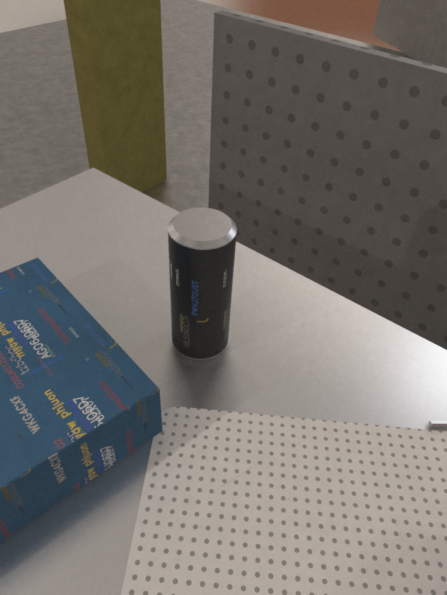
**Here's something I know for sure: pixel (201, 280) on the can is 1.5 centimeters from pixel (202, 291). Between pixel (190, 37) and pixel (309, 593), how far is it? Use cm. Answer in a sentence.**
A string stretched from pixel (309, 593) to pixel (190, 37) would measure 646.8 centimeters.

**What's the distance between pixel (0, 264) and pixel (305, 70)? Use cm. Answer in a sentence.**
The 3D distance between pixel (0, 264) and pixel (305, 70) comes to 68.1 centimeters.

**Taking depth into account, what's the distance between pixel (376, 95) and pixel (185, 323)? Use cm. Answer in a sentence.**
A string stretched from pixel (376, 95) to pixel (185, 323) would measure 62.1 centimeters.

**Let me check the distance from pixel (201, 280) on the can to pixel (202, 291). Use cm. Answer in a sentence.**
The distance from pixel (201, 280) on the can to pixel (202, 291) is 1.5 centimeters.

